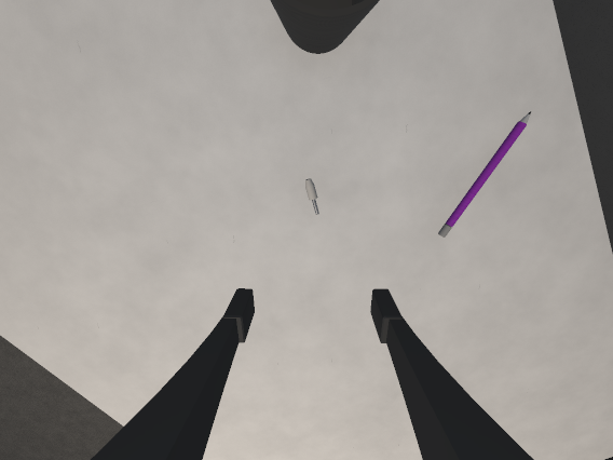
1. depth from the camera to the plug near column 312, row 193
Approximately 26.8 cm.
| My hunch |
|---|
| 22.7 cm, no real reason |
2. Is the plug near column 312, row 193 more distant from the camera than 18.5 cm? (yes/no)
Yes.
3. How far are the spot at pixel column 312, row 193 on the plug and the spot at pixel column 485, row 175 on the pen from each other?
Looks like 18.2 cm.
